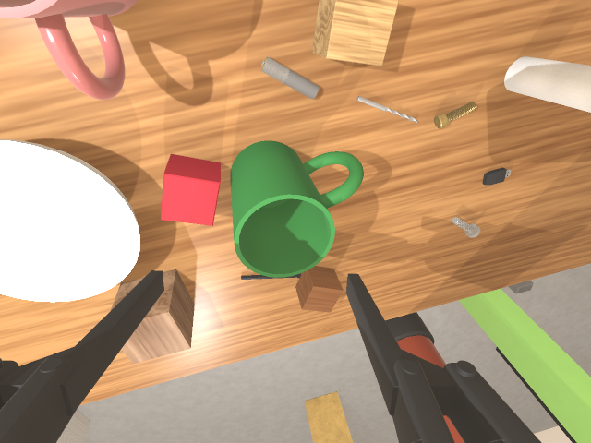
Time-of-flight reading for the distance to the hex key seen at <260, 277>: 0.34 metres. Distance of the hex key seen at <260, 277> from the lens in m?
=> 0.34 metres
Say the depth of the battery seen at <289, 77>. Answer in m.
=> About 0.229 metres
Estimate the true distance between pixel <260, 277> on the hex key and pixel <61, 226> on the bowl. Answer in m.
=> About 0.186 metres
